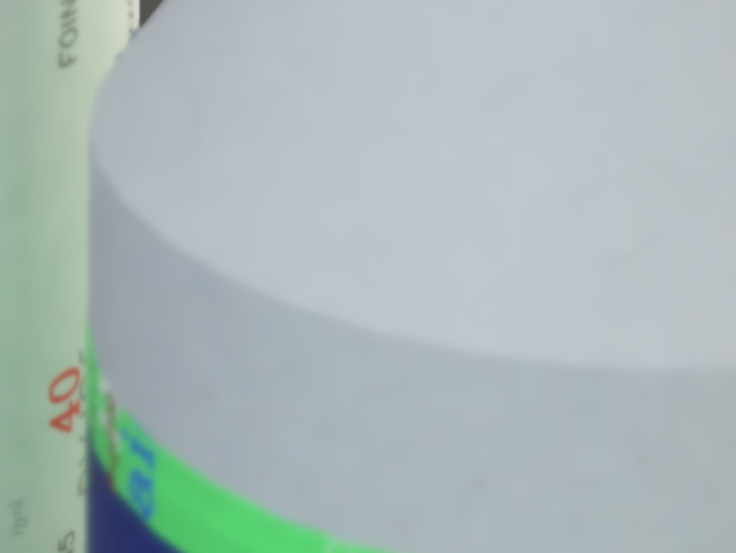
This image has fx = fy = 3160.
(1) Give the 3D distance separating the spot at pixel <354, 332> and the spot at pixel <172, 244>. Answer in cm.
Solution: 1.5 centimeters
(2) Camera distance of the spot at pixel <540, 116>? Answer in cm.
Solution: 18.5 centimeters
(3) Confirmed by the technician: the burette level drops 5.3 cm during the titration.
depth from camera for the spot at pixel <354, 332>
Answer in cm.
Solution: 18.6 centimeters
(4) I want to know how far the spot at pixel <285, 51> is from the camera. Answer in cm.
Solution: 19.3 centimeters
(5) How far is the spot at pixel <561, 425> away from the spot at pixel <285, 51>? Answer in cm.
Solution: 2.9 centimeters
